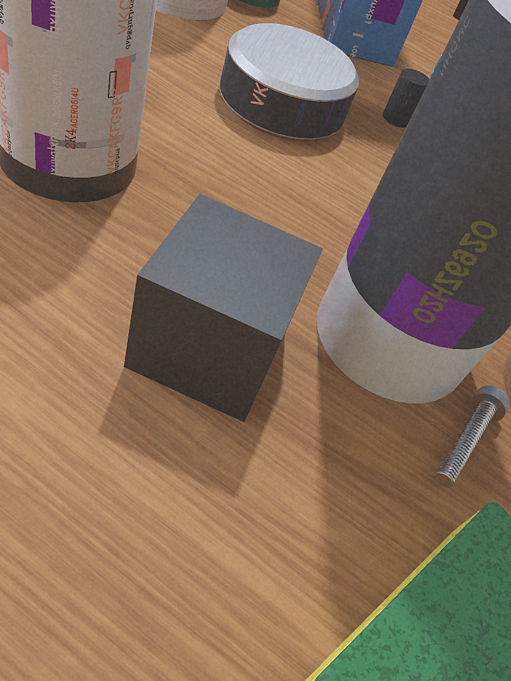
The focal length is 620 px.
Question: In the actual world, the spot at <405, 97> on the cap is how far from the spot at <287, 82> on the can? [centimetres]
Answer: Around 10 cm.

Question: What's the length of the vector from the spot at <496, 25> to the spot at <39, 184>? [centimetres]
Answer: Roughly 20.8 cm.

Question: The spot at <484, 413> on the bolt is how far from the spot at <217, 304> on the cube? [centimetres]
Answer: Estimated: 13.3 cm.

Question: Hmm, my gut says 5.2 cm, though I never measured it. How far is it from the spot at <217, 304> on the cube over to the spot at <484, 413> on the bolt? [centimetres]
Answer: It comes to 13.3 cm.

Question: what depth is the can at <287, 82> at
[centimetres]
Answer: Estimated at 35.6 cm.

